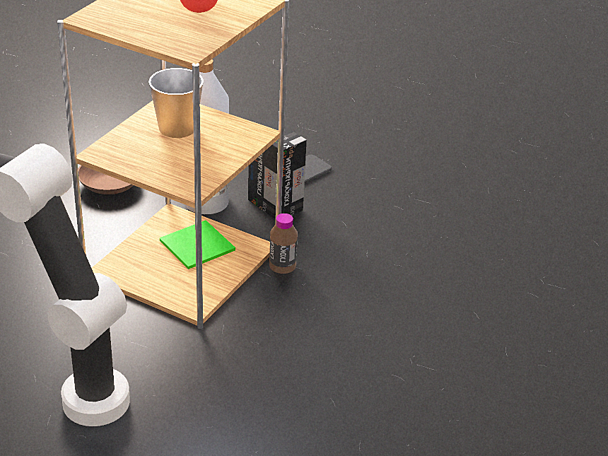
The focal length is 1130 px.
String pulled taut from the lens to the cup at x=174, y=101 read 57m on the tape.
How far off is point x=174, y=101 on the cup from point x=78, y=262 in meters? approximately 0.39m
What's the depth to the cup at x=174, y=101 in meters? That 57m doesn't fit this picture. I'd estimate 1.87m.
